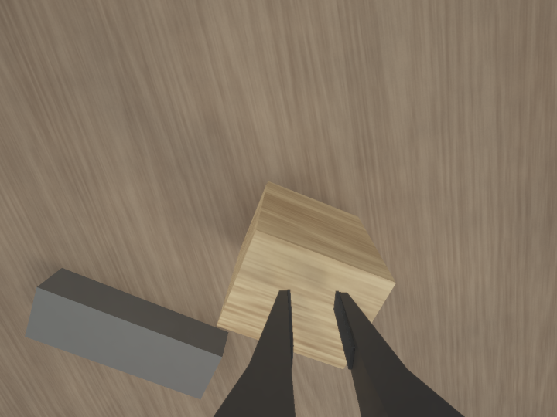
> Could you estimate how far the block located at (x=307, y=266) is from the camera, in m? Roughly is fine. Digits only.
0.15
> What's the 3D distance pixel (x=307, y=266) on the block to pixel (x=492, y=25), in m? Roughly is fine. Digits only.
0.17
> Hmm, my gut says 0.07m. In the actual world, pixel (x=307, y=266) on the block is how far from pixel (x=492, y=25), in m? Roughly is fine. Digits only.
0.17
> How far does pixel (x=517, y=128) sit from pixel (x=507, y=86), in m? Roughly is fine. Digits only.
0.03
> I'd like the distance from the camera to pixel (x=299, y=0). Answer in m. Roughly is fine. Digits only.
0.18
